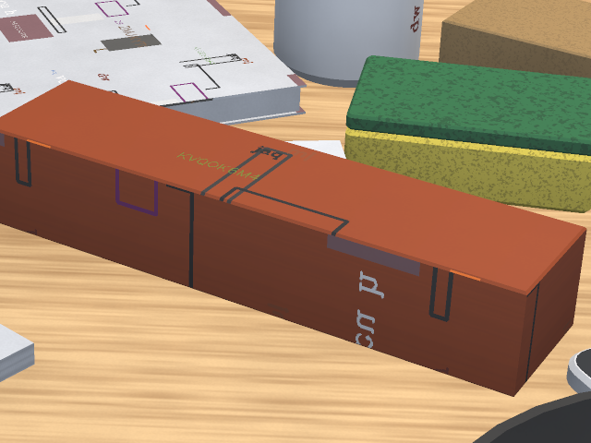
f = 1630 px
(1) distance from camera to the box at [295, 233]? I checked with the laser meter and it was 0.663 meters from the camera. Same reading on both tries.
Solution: 0.663 meters
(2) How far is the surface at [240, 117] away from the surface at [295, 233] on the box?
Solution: 0.205 meters
